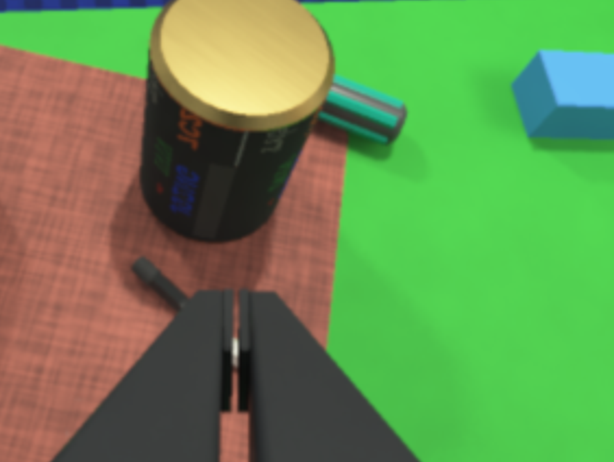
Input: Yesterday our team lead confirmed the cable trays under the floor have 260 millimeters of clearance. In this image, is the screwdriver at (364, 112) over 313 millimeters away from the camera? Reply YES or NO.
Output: YES
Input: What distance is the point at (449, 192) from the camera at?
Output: Roughly 396 millimeters from the viewpoint.
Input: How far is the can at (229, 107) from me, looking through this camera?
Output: 250 millimeters.
